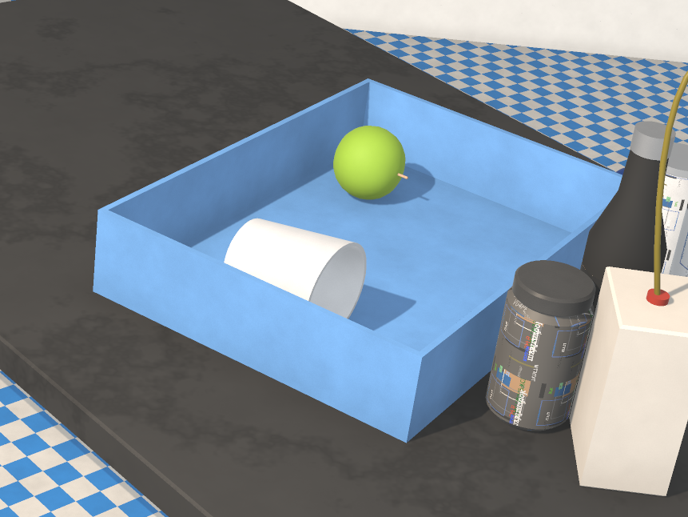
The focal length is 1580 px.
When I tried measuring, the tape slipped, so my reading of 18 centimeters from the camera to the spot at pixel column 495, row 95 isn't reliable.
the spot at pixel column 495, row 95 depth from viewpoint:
381 centimeters
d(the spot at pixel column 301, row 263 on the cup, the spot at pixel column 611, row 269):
23.8 centimeters
